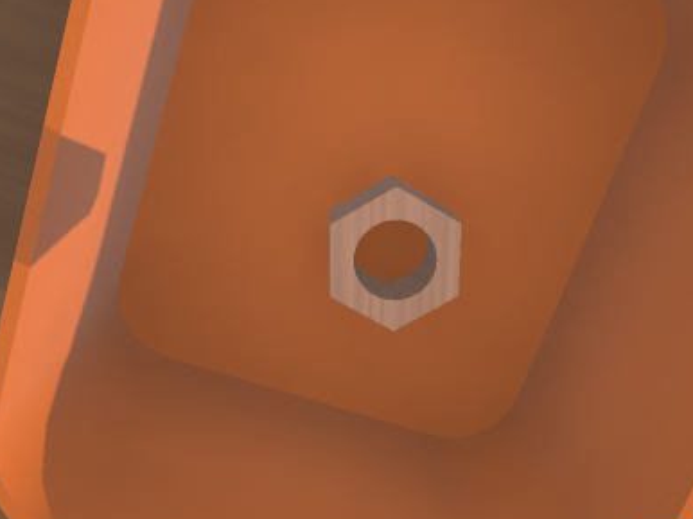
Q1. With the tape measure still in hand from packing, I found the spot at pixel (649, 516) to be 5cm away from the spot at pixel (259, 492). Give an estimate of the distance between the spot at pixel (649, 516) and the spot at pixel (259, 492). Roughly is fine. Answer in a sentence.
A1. The 3D distance between the spot at pixel (649, 516) and the spot at pixel (259, 492) comes to 5cm.

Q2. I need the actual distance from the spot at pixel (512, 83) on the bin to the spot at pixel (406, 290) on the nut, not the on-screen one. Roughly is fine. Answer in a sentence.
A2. Between the spot at pixel (512, 83) on the bin and the spot at pixel (406, 290) on the nut, the distance is 4cm.

